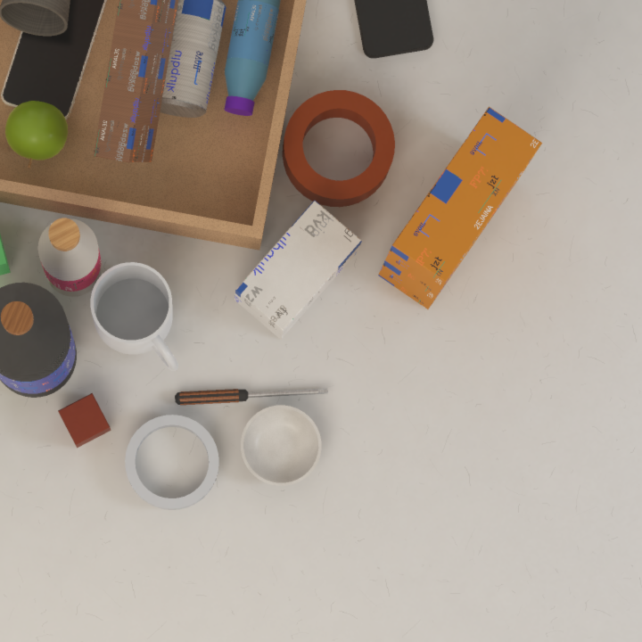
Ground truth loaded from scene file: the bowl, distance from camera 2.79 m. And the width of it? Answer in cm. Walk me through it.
Distance ~ 279.0 cm (your figure)
Edge pixels: (241, 445), (320, 445)
Size in the image = 320 - 241 = 79 px
Focal length ~ 2820 px
Actual size = distance * size in the image / focal length = 279.0 * 79 / 2820 = 7.8 cm
